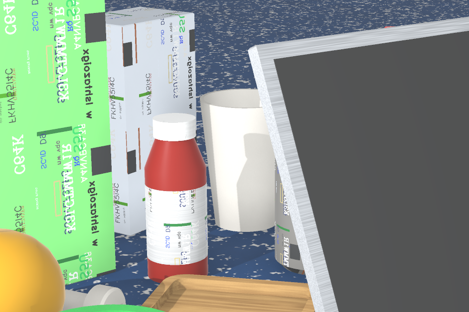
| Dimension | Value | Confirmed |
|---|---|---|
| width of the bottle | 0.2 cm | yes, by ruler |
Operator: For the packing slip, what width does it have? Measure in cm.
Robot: I think there's been a mix-up: it looks like 4.3 cm, not 0.2 cm.
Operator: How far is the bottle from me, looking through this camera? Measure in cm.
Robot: 81.1 cm
